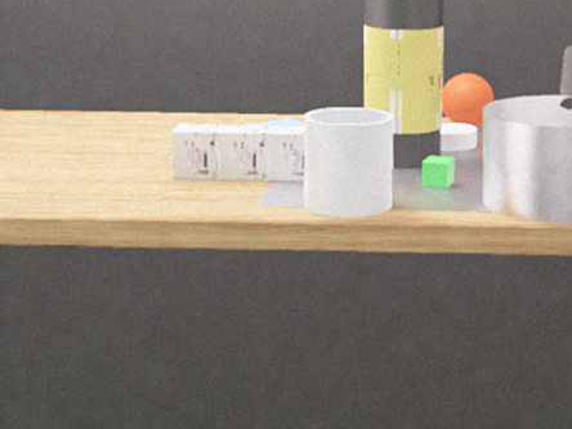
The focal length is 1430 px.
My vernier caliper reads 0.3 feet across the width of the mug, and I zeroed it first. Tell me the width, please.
0.3 feet
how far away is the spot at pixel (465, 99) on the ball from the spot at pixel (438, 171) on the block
1.1 feet
